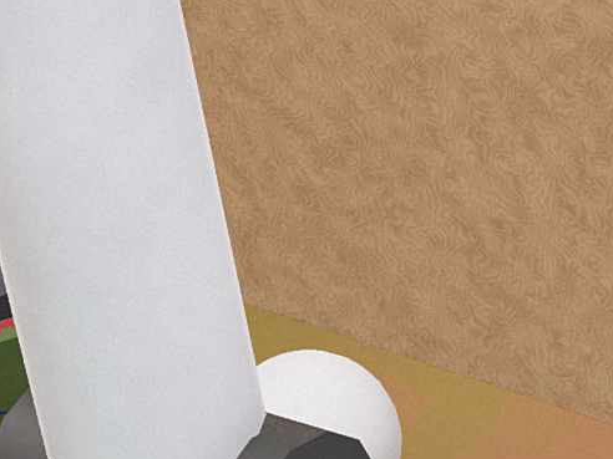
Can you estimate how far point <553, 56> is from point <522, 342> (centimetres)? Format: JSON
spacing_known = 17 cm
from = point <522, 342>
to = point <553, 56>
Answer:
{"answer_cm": 17}
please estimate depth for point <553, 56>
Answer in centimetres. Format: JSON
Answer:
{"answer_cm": 168}
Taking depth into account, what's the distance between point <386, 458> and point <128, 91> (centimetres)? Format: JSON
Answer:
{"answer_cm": 29}
